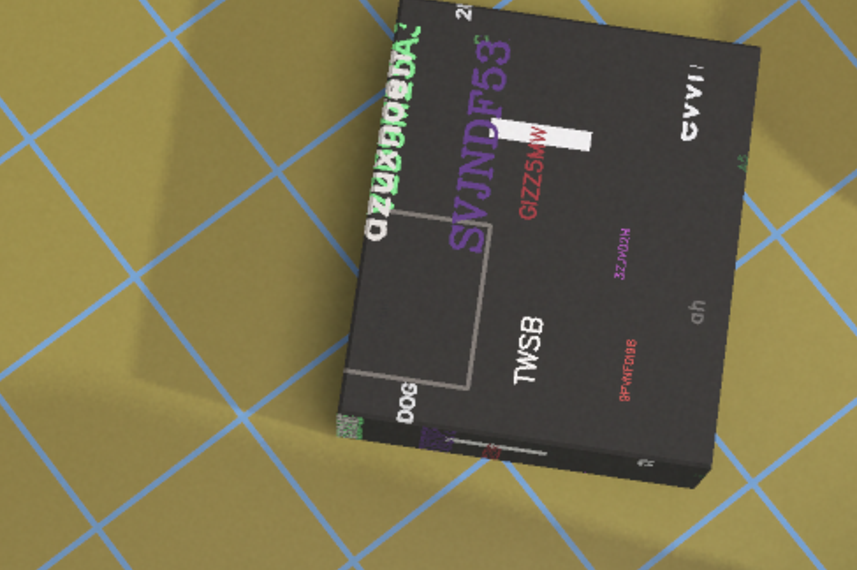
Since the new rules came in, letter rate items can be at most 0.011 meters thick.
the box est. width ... 0.074 meters
